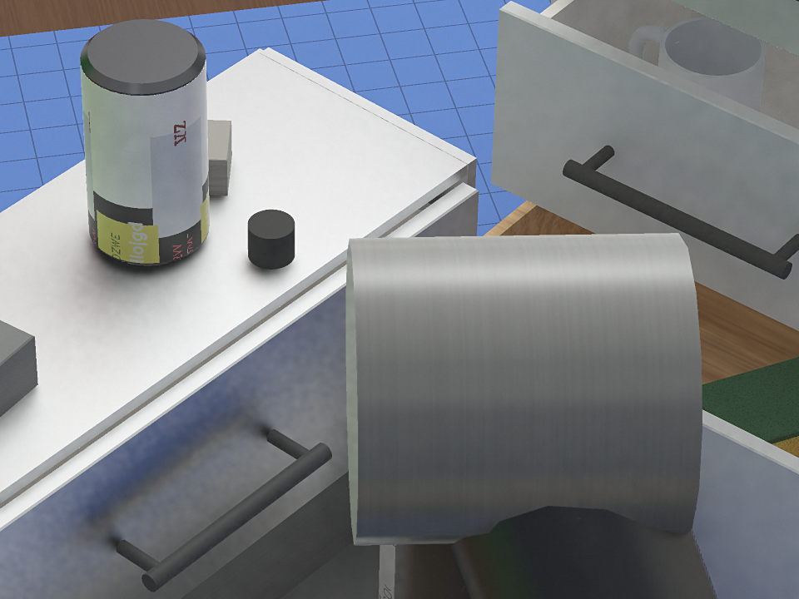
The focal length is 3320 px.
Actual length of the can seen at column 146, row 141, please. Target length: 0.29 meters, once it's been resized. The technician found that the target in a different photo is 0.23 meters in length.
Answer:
around 0.13 meters
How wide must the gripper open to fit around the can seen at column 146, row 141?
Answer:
around 0.07 meters
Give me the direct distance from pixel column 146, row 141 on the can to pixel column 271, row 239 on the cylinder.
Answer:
around 0.09 meters
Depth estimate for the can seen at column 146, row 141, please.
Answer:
around 1.74 meters
